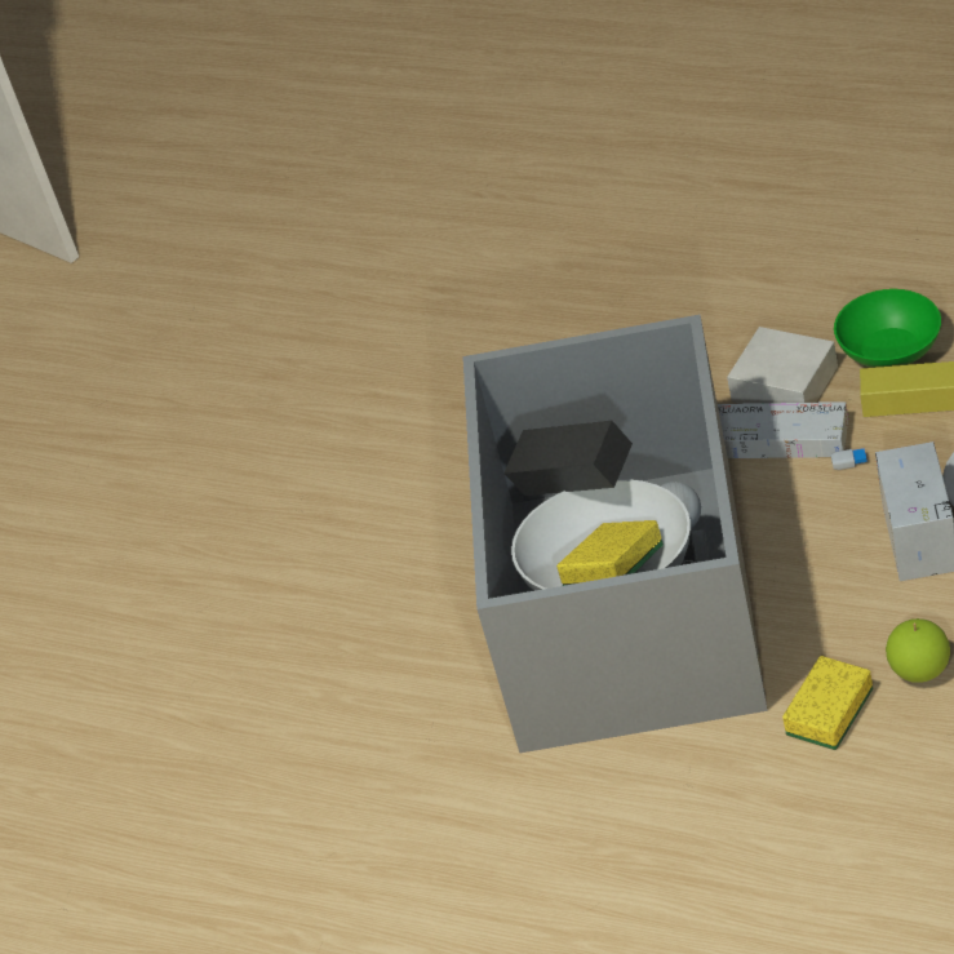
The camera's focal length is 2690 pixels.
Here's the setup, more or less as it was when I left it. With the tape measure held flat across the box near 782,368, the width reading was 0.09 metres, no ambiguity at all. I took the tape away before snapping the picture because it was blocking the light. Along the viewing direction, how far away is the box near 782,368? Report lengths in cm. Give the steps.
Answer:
Physical size = 9.0 cm, as given
Edges: (738, 362), (828, 380)
Apparent size = √((828 - 738)² + (380 - 362)²) = 92 px
Depth = focal length × physical size / apparent size = 2690 × 9.0 / 92 = 263.2 cm
